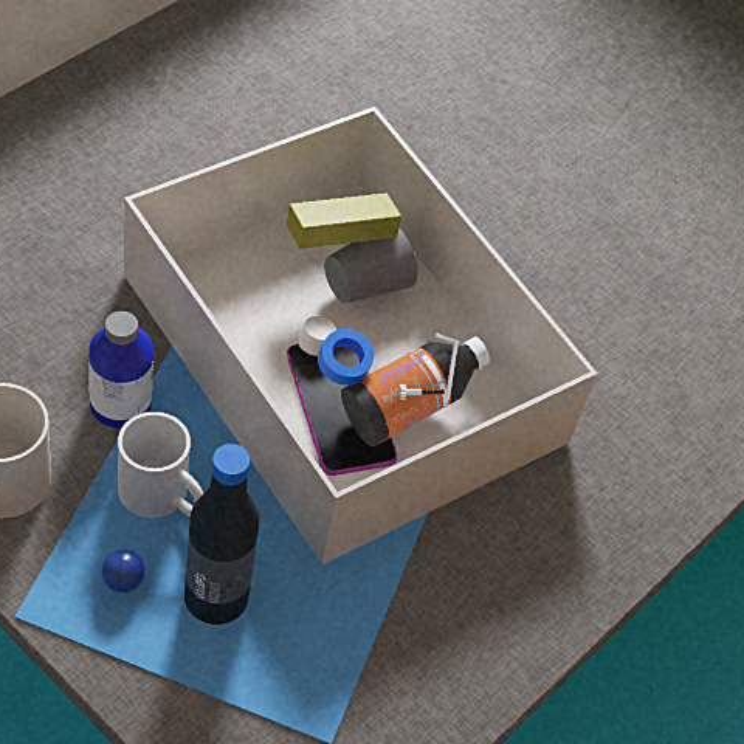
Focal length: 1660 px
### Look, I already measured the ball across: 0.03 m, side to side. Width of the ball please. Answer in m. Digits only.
0.03

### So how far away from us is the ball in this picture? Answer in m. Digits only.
1.2

